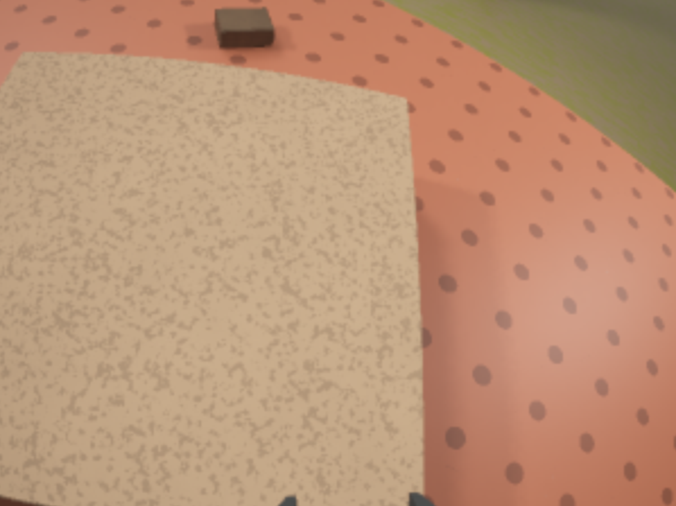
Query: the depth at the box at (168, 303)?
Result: 19.3 cm or so.
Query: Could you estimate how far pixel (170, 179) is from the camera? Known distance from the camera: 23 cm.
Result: That's 23 cm.
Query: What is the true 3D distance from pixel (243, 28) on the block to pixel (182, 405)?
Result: It comes to 31.1 cm.
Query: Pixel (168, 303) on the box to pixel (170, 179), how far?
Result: Straight line: 6.4 cm.
